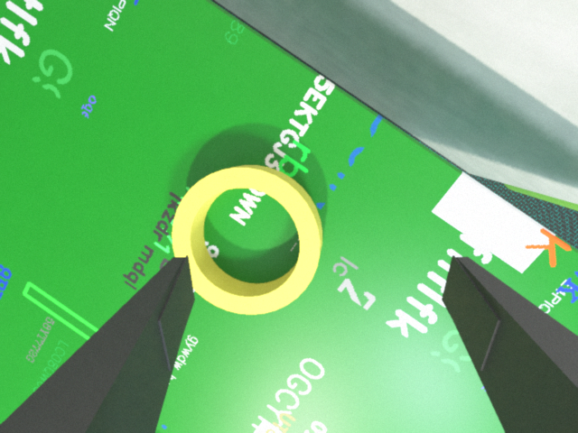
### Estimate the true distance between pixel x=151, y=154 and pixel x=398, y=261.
Around 0.194 metres, point to point.

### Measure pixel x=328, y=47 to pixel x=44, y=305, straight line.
About 0.557 metres apart.

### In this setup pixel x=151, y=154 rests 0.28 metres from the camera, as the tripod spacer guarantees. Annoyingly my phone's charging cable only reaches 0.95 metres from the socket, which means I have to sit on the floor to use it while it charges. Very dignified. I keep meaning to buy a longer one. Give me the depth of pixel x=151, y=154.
I'll go with the given 0.28 metres.

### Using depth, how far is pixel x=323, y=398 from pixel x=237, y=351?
I get 0.081 metres.

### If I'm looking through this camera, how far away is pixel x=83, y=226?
The camera is 0.302 metres from pixel x=83, y=226.

